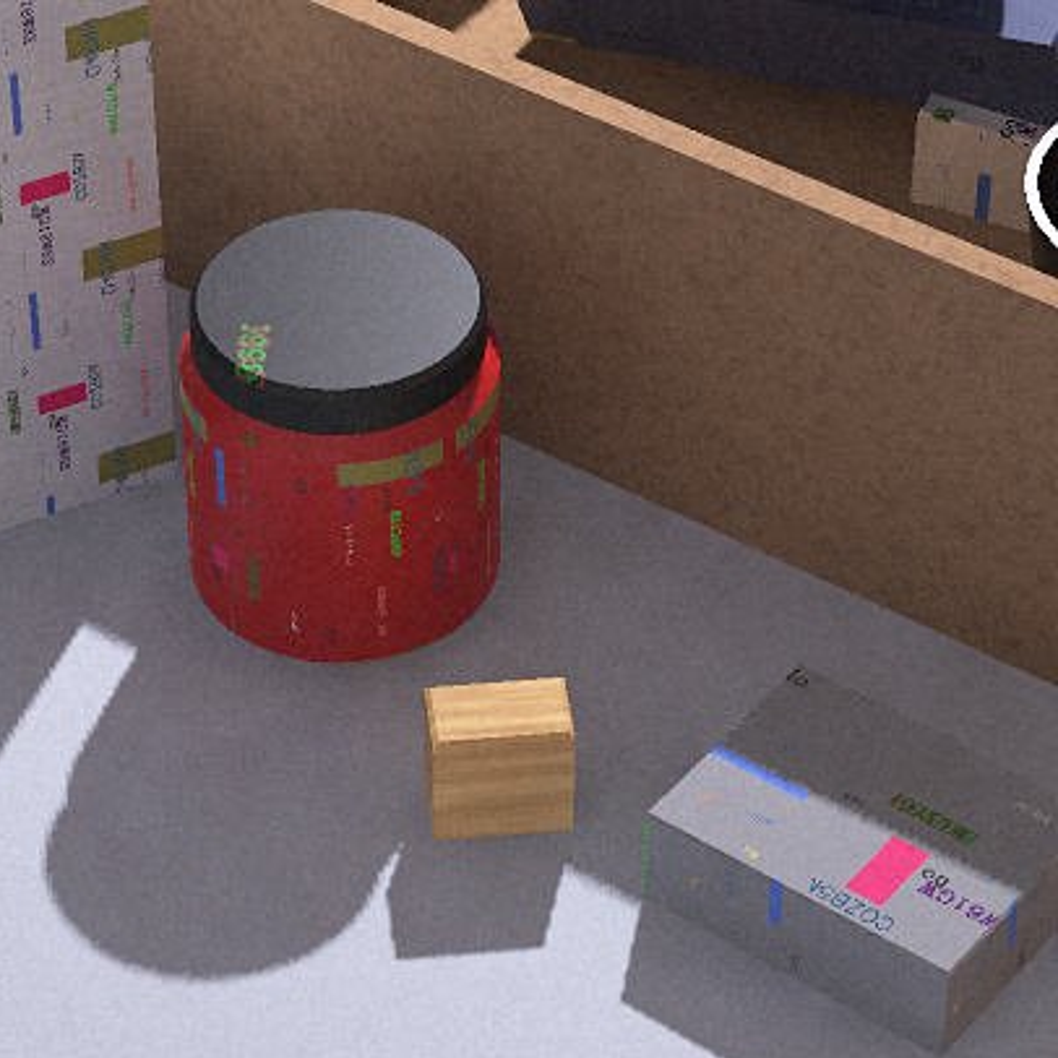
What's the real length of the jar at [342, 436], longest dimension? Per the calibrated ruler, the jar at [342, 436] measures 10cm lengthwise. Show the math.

Real size ≈ 10.0 cm (from the question)
So the length is 10.0 cm.
